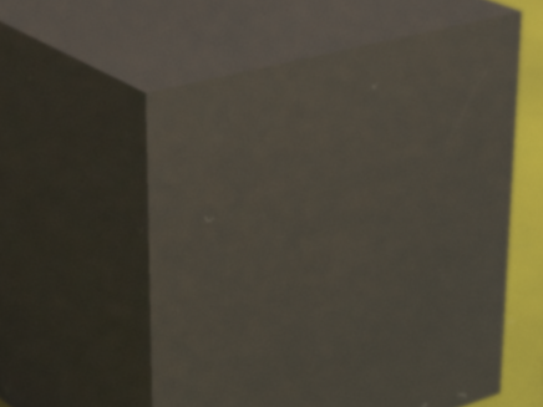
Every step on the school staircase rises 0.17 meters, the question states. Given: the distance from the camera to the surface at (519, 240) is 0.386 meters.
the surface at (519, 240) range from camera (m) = 0.386
